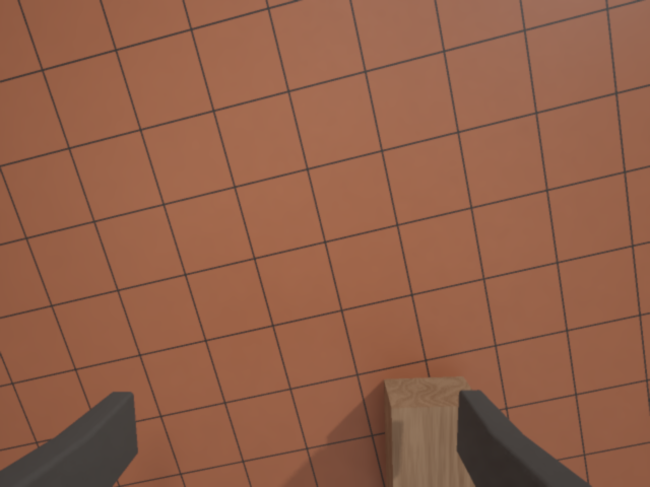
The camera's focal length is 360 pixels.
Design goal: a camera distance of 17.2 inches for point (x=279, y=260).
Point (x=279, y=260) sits 5.7 inches from the camera.
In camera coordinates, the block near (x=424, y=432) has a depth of 5.3 inches.
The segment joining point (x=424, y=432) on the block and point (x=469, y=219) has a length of 3.2 inches.
